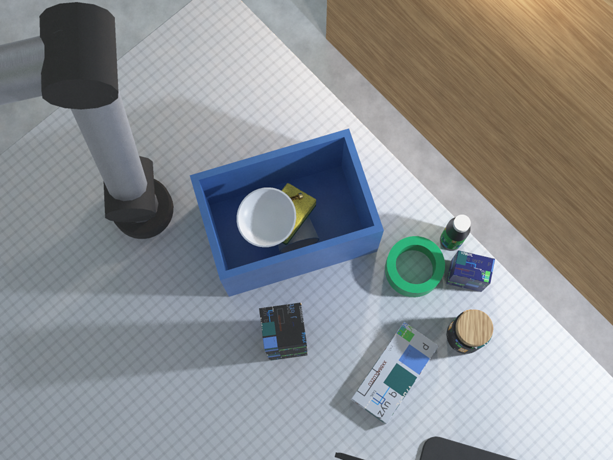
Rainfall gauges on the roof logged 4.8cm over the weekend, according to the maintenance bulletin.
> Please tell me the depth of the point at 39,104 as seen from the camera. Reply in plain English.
The camera is separated from the point at 39,104 by 260.4cm.
